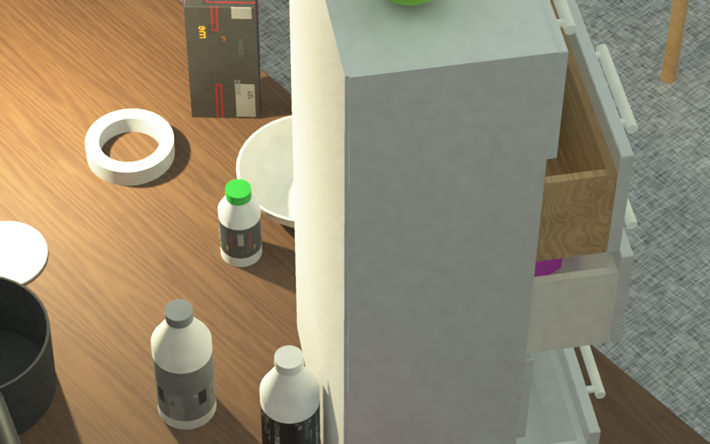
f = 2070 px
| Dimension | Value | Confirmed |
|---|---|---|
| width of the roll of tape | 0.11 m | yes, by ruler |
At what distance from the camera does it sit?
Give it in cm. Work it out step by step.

Actual size ~ 11.0 cm (given)
Endpoints: (86, 151), (173, 142)
Size in pixels = sqrt((173 - 86)**2 + (151 - 142)**2) = 87 px
Distance from the camera = focal length * actual size / size in pixels = 2070 * 11.0 / 87 = 261.7 cm
